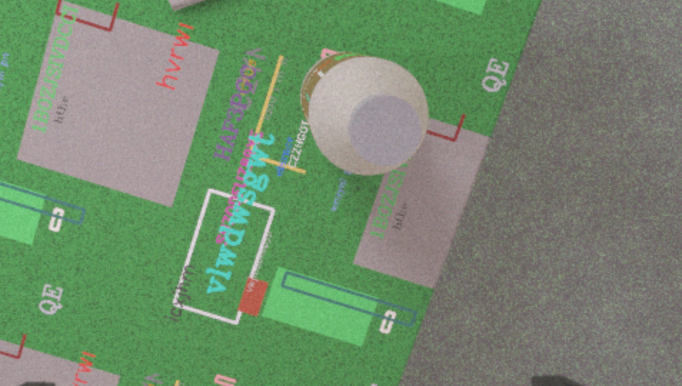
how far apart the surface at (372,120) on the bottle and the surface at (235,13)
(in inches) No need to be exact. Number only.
8

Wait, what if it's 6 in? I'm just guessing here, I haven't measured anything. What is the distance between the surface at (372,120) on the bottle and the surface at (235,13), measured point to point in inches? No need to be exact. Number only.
8

